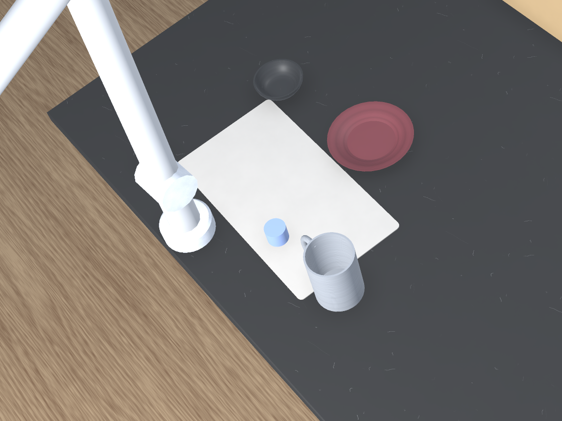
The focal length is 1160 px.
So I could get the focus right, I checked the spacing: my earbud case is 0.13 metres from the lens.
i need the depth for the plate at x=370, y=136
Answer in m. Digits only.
1.95

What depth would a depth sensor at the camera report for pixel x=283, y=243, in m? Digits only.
1.86

